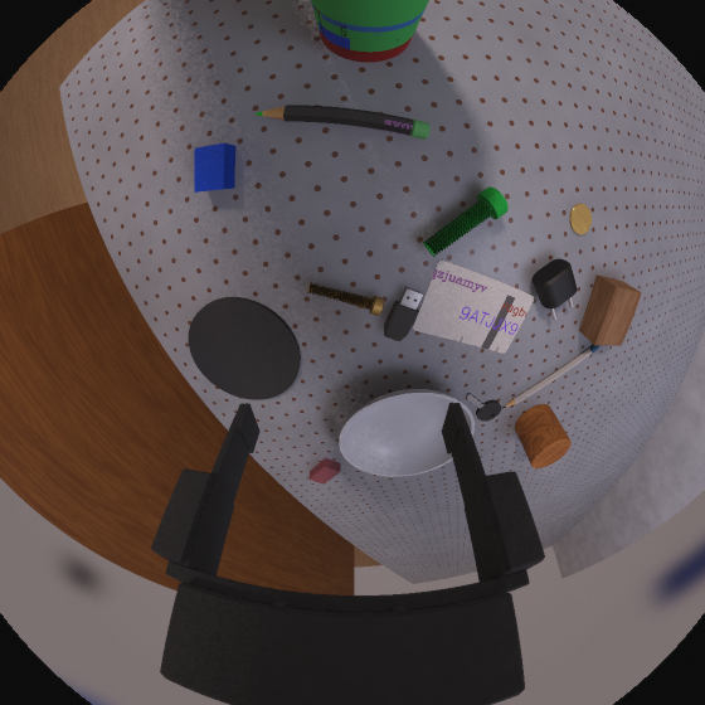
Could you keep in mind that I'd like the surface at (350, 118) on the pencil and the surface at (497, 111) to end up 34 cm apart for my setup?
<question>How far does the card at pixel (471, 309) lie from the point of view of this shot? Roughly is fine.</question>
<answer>approx. 18 cm</answer>
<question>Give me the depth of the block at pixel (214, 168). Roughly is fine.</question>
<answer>approx. 11 cm</answer>
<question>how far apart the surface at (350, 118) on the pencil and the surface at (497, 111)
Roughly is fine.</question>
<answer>approx. 9 cm</answer>
